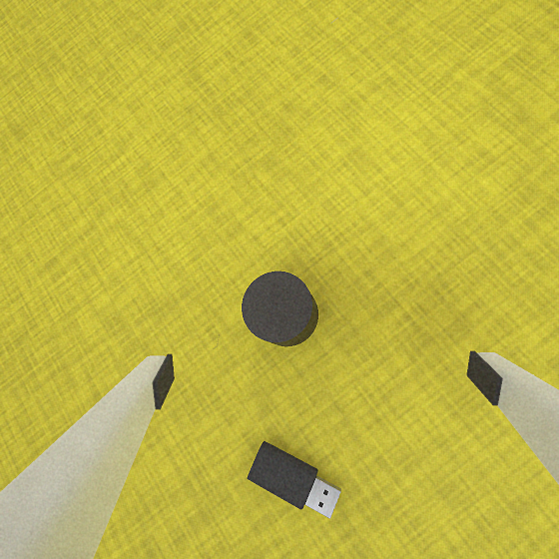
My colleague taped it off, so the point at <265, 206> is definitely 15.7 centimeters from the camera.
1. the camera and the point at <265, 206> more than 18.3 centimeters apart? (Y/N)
N.
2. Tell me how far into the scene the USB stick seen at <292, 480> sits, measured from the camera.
About 12.6 centimeters.
